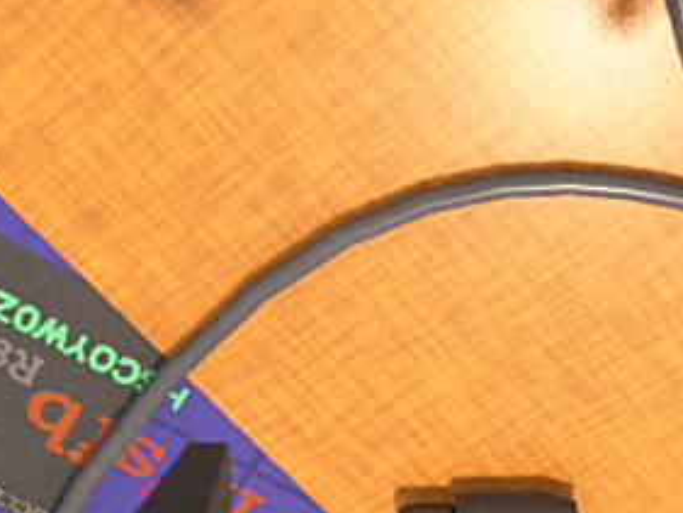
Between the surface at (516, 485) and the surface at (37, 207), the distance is 127 mm.
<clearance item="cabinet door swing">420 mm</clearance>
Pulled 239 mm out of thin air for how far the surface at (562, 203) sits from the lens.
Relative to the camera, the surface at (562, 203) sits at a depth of 228 mm.
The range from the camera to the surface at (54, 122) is 233 mm.
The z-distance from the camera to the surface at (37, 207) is 243 mm.
